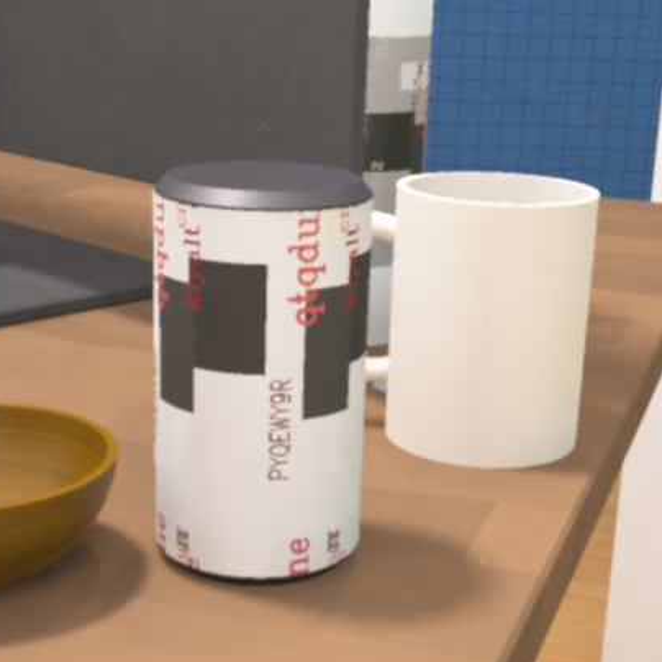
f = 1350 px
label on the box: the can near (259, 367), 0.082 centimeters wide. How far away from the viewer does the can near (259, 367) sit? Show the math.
0.082 centimeters can't be right, so I'll go by the picture.
True size ≈ 6.4 cm
Edge pixels: (154, 373), (364, 373)
Apparent size = 364 − 154 = 210 px
Distance = focal length × true size / apparent size = 1350 × 6.4 / 210 = 41.1 cm
